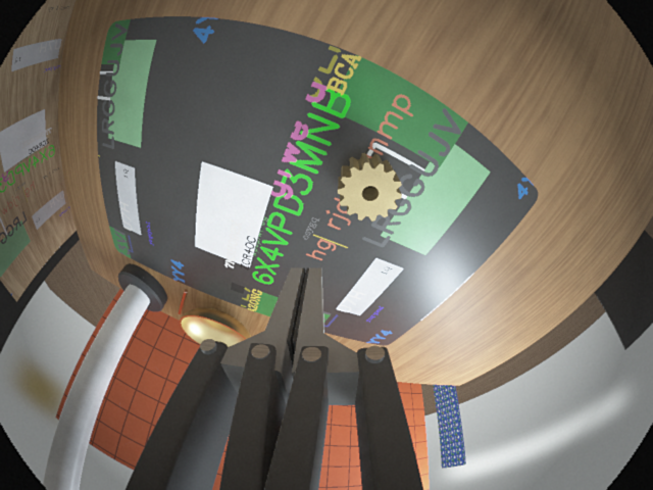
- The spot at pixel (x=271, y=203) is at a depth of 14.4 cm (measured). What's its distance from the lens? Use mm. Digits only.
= 144
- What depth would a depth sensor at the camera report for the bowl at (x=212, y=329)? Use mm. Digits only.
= 253
